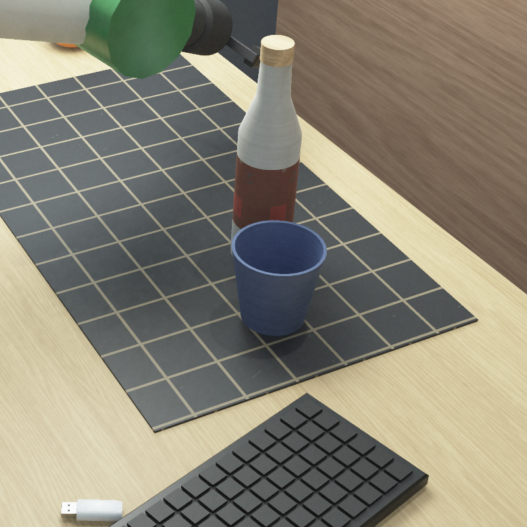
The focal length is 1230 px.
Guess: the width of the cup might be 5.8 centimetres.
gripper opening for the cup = 7.6 centimetres
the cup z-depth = 108.9 centimetres
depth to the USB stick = 94.7 centimetres
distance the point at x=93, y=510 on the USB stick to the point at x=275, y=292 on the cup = 26.7 centimetres
